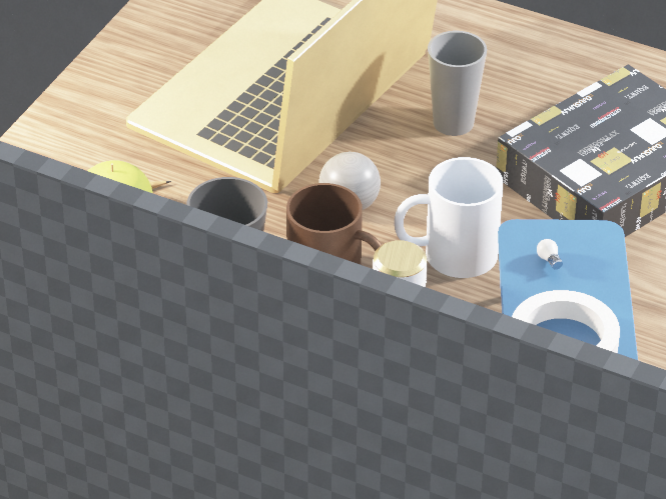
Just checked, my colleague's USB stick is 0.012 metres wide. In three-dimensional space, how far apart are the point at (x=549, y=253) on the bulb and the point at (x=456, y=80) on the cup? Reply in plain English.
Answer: It comes to 0.32 metres.
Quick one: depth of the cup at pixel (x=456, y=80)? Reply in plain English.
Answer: Looks like 2.75 metres.
